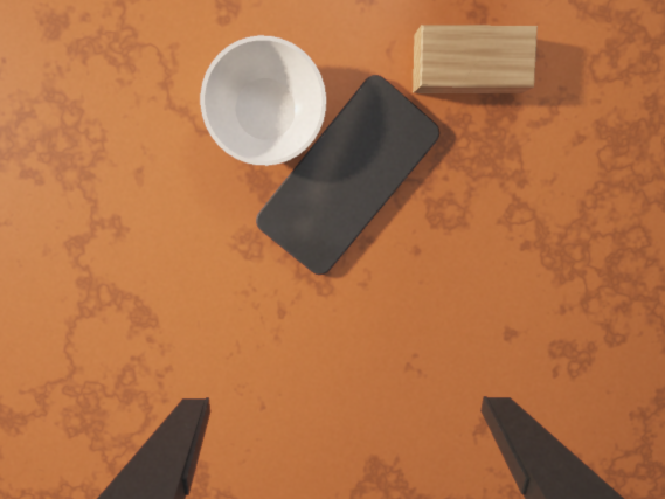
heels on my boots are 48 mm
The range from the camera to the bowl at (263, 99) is 377 mm.
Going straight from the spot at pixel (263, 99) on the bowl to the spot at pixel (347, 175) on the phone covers 90 mm.
